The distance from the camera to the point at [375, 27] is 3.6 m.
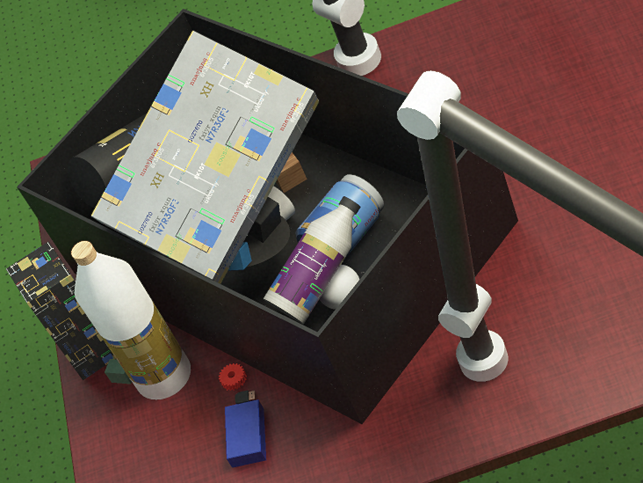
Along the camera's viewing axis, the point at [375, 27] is 3.6 m out.
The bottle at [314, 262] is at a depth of 2.04 m.
